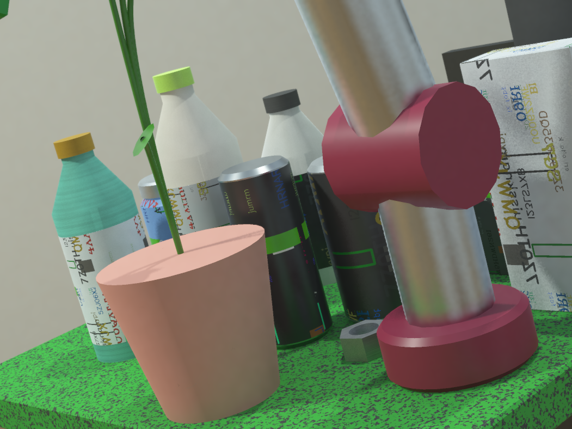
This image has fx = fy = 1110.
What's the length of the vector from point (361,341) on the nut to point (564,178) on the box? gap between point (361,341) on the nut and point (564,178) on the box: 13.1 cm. Using the given value, 13.1 cm.
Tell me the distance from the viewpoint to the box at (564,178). 53.6 cm.
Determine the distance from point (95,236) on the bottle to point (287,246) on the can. 13 cm
